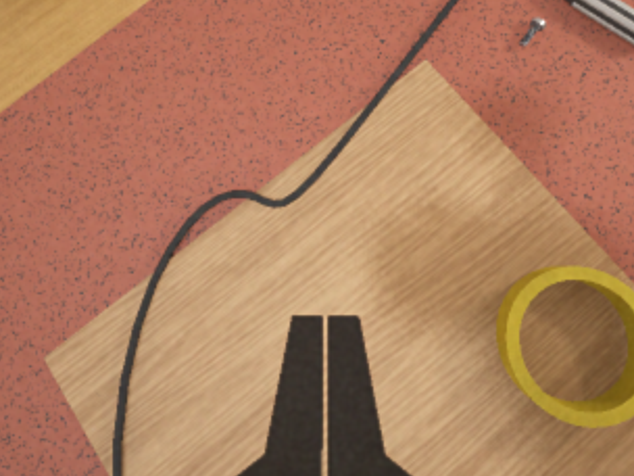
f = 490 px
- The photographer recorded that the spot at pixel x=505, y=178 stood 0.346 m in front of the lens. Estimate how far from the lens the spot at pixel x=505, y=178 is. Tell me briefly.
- Using the given value, 0.346 m.
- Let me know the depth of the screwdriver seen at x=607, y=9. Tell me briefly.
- That's 0.325 m.
